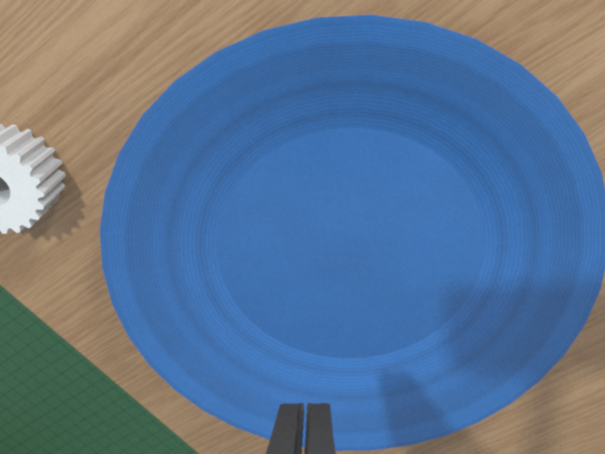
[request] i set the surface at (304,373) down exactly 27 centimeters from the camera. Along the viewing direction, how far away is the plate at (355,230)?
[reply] Depth: 23.5 centimeters.
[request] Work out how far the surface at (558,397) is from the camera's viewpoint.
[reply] It's 28 centimeters away.
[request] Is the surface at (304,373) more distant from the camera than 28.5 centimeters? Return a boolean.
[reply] False
